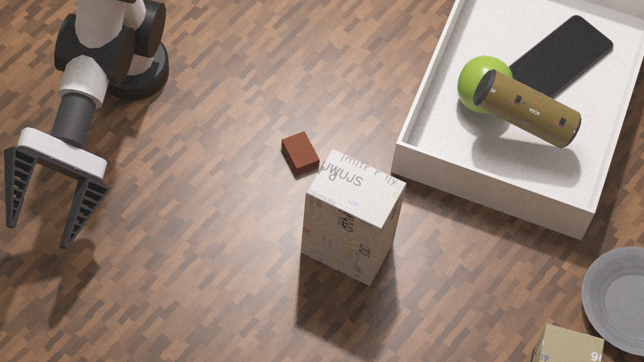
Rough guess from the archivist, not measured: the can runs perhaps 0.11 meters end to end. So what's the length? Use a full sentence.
The true length of the can, not its pixel size, is 0.14 meters.
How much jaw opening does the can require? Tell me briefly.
Measured across, the can comes to 0.05 meters.
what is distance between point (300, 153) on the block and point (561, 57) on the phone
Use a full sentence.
The vector from point (300, 153) on the block to point (561, 57) on the phone has a length of 0.4 meters.
